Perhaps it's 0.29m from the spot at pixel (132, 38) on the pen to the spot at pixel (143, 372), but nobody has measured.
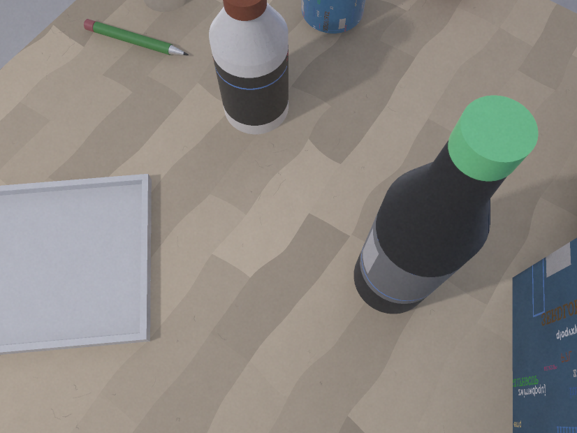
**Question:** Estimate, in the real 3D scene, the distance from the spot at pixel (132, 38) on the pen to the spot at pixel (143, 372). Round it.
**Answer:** 0.31m

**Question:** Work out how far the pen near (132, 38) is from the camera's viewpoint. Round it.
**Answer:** 0.49m

